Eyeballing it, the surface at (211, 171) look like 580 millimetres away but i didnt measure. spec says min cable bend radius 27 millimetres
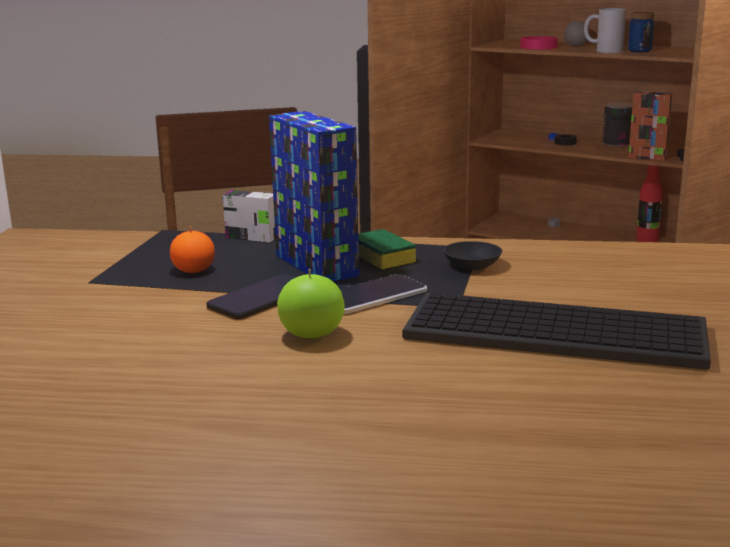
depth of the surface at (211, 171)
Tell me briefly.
Its depth is about 2880 millimetres.
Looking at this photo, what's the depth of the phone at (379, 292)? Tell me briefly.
Looks like 1302 millimetres.
